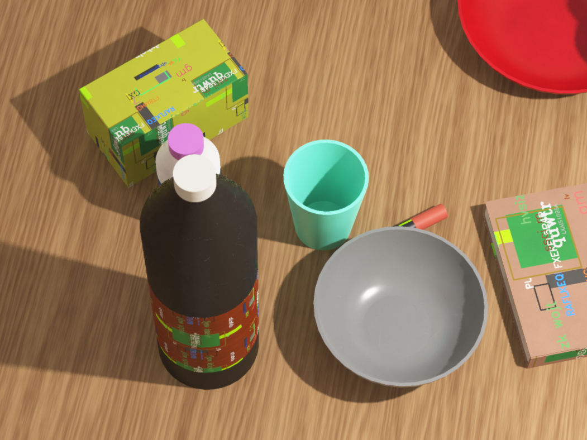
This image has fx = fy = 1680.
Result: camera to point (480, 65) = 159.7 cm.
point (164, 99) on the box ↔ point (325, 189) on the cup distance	16.5 cm
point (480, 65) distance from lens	159.7 cm
